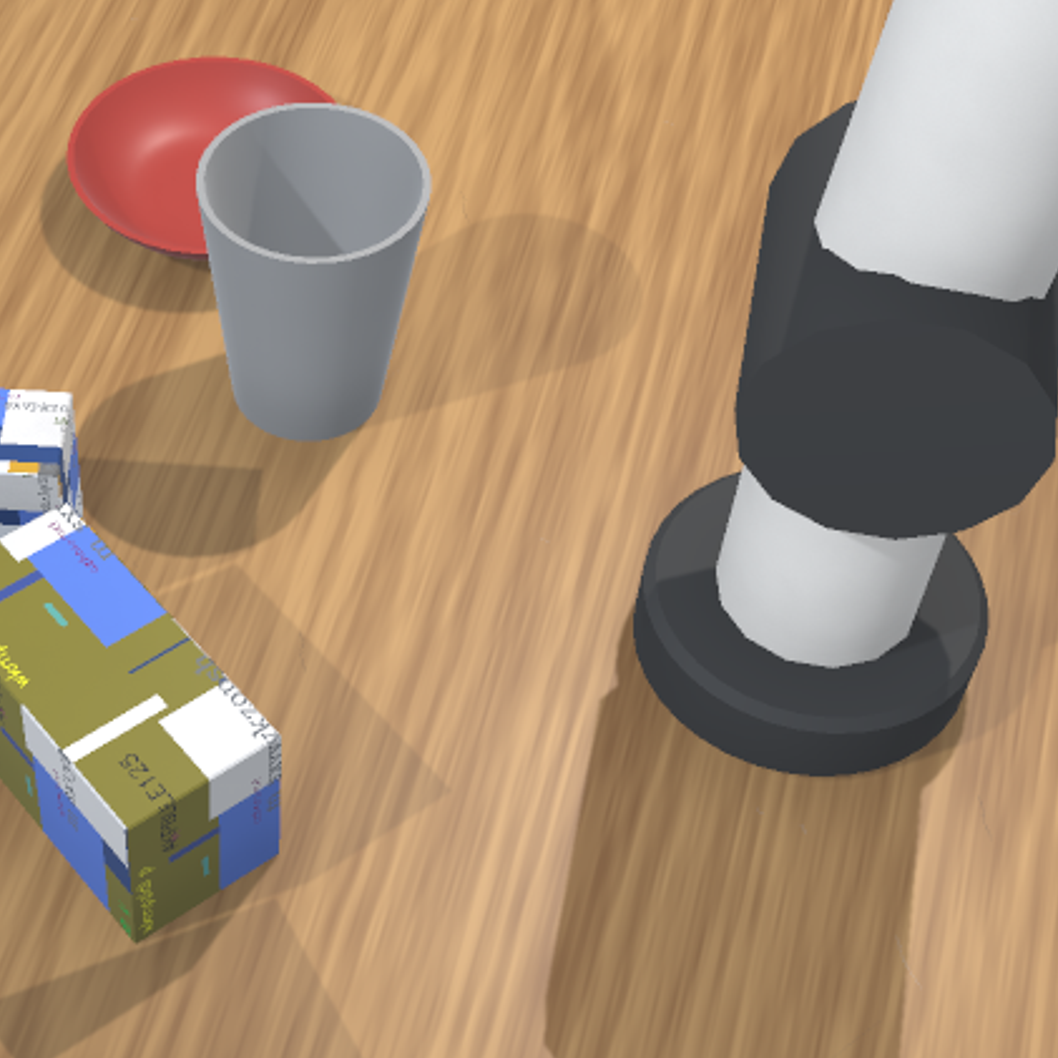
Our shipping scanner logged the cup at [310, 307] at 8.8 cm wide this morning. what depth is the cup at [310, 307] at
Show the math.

Real size = 8.8 cm (from the question)
Edges: (207, 246), (405, 294)
Size in pixels = √((405 - 207)² + (294 - 246)²) = 204 px
Focal length ≈ 2300 px
Depth = focal length × real size / size in pixels = 2300 × 8.8 / 204 = 99.2 cm
